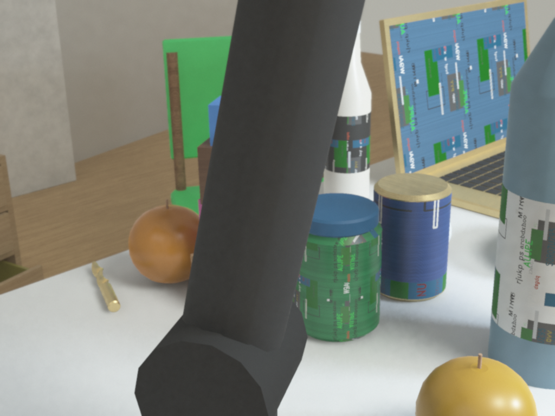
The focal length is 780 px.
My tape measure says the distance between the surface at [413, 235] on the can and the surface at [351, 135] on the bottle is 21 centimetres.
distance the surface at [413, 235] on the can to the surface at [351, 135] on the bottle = 21 centimetres.
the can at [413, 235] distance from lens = 54 centimetres.
